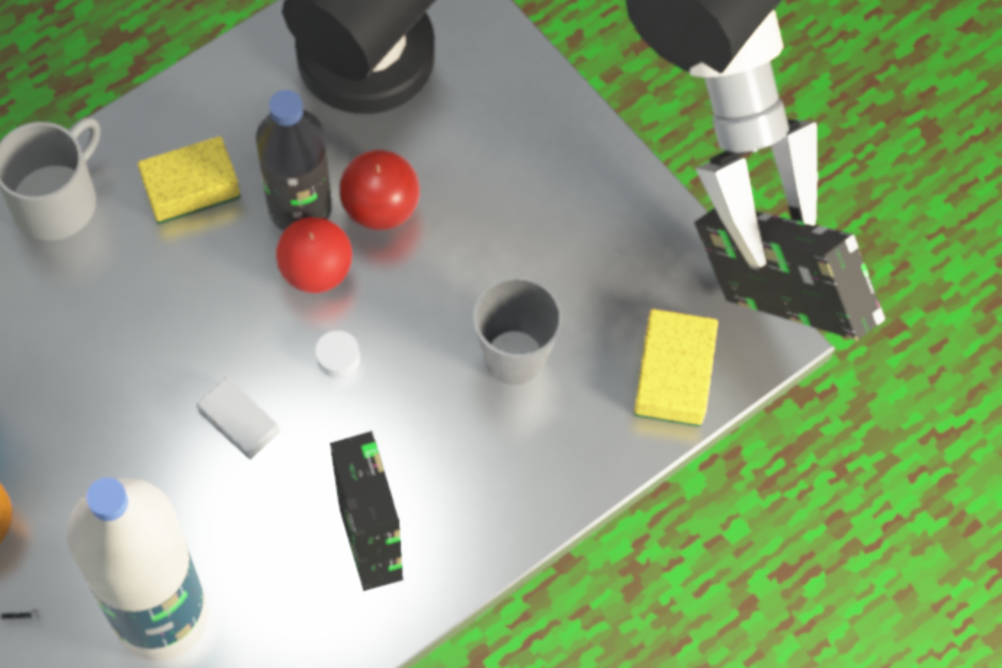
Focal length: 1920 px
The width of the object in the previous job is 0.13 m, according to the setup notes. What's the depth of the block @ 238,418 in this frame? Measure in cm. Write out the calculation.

Real size ~ 4.2 cm
Opposite edges: (223, 434), (255, 402)
Apparent size = sqrt((255 - 223)**2 + (434 - 402)**2) = 45 px
Distance = focal length * real size / apparent size = 1920 * 4.2 / 45 = 179.2 cm
